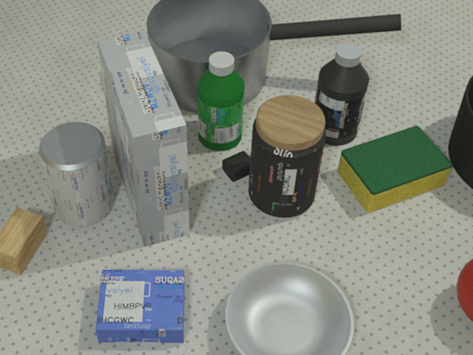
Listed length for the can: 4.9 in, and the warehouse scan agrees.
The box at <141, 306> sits 28.7 in from the camera.
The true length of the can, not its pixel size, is 4.9 in.
